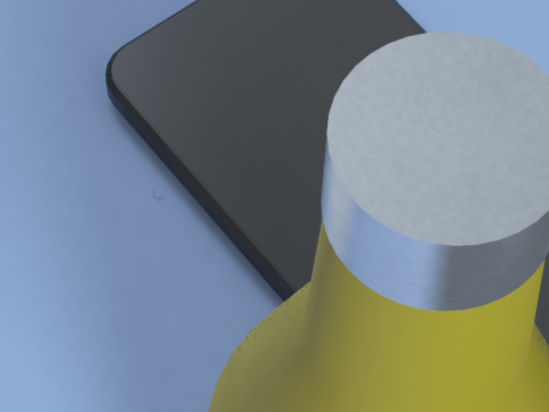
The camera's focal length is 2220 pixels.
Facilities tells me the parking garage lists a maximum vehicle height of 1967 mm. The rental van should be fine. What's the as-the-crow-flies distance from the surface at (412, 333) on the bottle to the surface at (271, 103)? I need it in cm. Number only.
25.3
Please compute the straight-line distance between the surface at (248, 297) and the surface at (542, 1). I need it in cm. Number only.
11.2
